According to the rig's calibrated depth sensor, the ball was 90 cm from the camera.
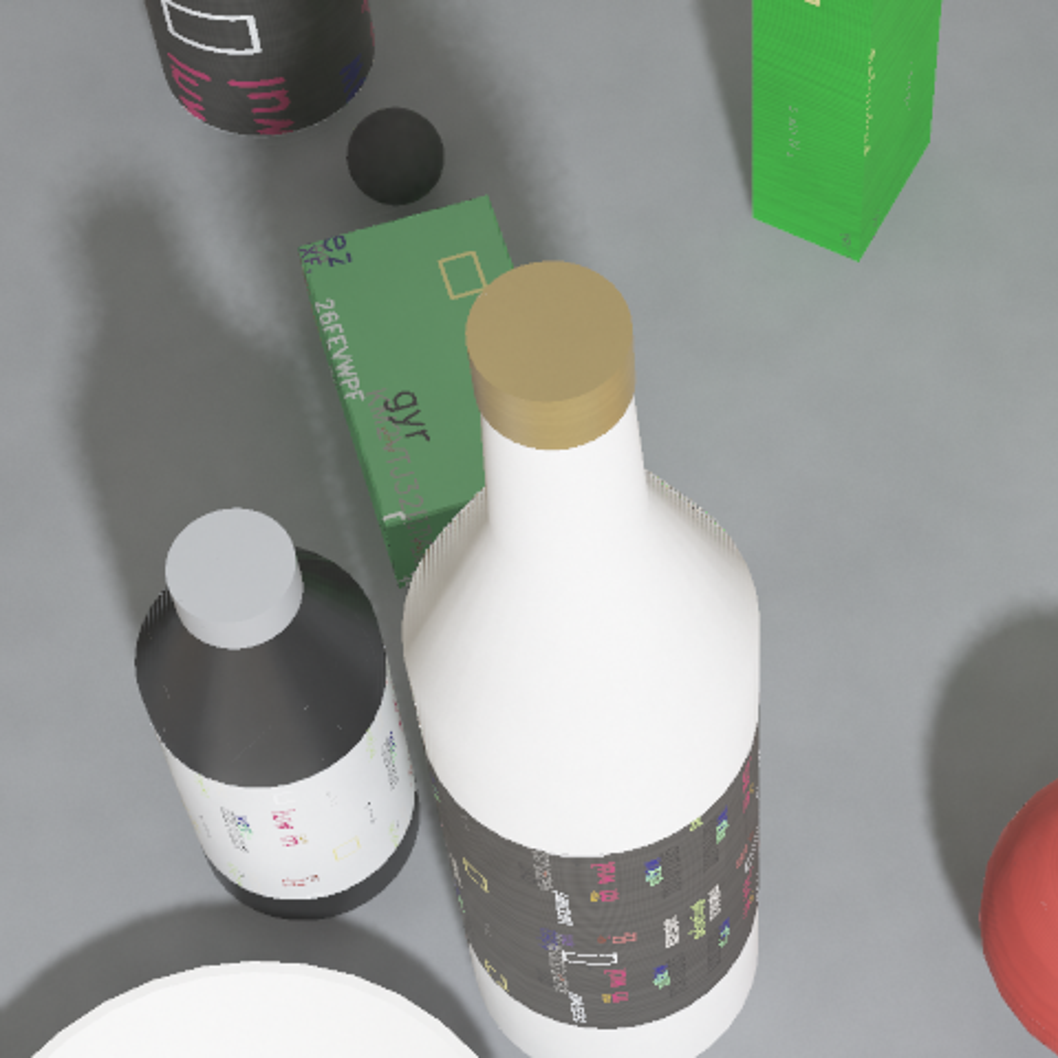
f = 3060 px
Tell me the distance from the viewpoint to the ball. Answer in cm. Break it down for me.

Distance = 90.0 cm, as given
There's nothing to calculate: the depth is 90.0 cm.
